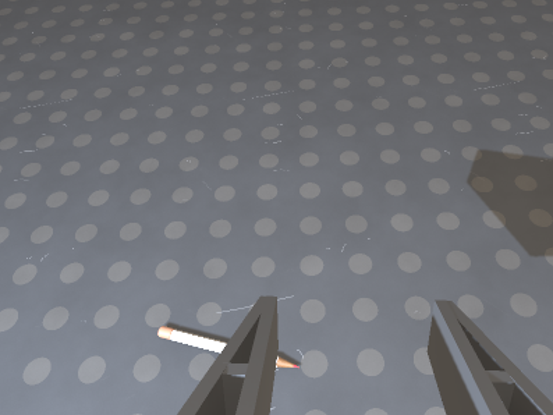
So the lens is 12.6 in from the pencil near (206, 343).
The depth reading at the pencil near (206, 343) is 12.6 in.
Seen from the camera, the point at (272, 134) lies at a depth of 18.4 in.
